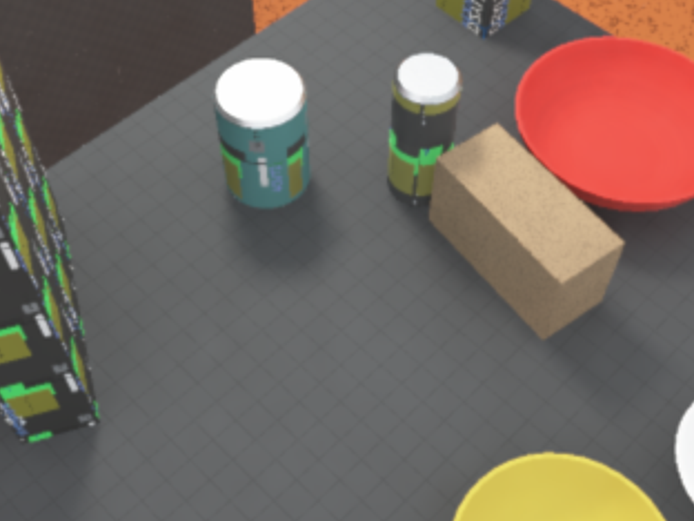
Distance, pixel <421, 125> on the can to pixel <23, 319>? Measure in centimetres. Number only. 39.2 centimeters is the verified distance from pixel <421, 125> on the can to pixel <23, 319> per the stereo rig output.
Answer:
39.2
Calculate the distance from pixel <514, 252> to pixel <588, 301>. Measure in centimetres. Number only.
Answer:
9.5
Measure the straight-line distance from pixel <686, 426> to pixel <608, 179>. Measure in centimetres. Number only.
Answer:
29.6
